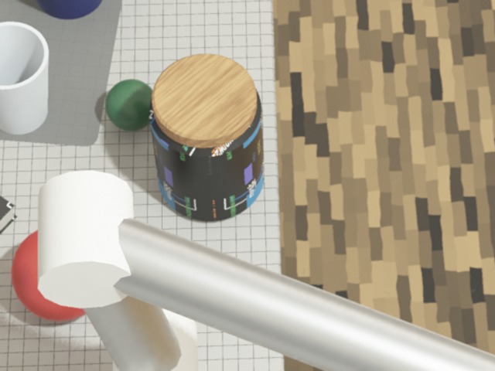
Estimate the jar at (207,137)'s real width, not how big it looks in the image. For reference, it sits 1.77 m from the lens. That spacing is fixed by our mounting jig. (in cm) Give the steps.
Depth = 177.0 cm, as given
Opposite edges: (152, 141), (262, 133)
Size in pixels = √((262 - 152)² + (141 - 133)²) = 110 px
Focal length ≈ 2020 px
Real size = depth × size in pixels / focal length = 177.0 × 110 / 2020 = 9.6 cm
